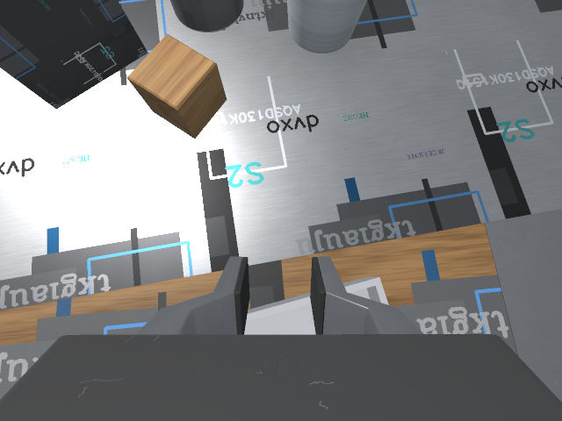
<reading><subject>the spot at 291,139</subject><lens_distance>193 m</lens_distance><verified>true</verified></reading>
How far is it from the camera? Roughly 193 mm. The 193 m figure must have the wrong number or unit.
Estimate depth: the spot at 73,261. 173 mm
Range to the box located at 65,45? 167 mm
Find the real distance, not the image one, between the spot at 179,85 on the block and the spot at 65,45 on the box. 77 mm
